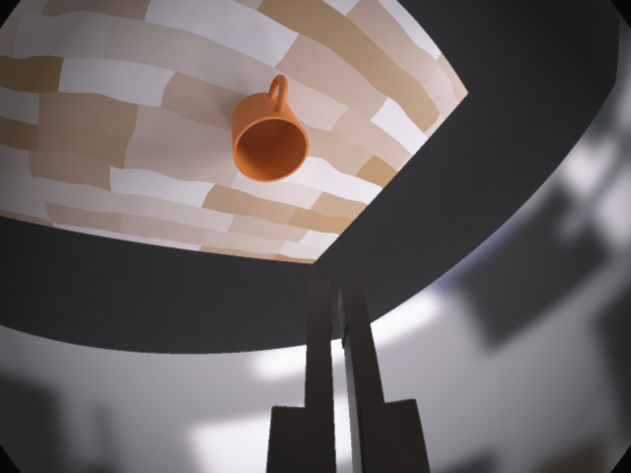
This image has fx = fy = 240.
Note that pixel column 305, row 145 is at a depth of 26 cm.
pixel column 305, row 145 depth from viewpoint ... 26 cm
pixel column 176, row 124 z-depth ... 25.7 cm
